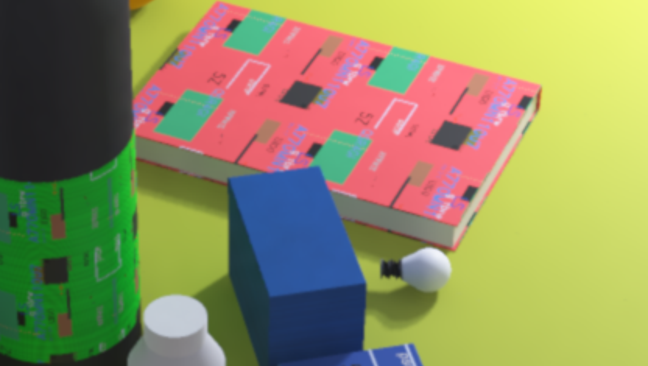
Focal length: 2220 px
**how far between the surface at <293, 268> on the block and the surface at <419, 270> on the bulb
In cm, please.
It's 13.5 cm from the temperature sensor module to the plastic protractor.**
10.2

